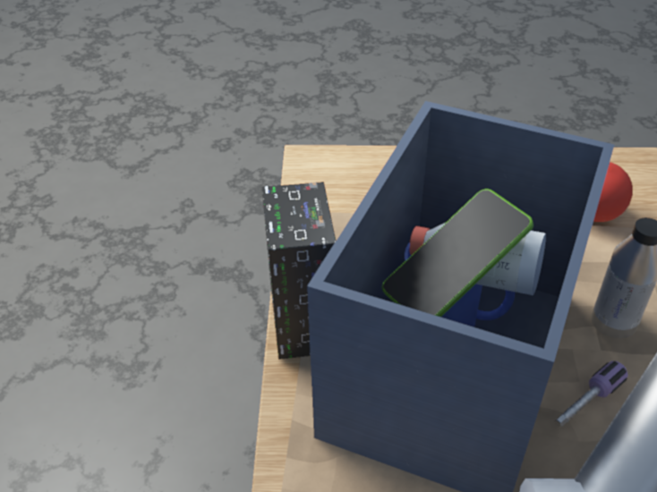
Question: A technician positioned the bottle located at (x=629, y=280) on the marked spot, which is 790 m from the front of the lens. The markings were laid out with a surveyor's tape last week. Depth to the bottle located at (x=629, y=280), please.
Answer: Roughly 789 mm. The 790 m figure must have the wrong number or unit.

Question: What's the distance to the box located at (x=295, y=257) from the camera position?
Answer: Roughly 731 mm

